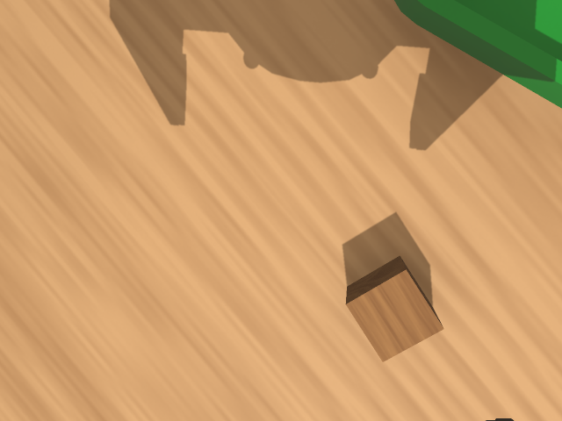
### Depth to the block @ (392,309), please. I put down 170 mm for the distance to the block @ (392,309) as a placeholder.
I'd estimate 142 mm.

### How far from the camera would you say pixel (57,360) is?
Looks like 183 mm.

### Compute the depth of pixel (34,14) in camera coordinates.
That's 170 mm.

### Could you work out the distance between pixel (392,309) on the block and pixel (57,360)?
126 mm or so.

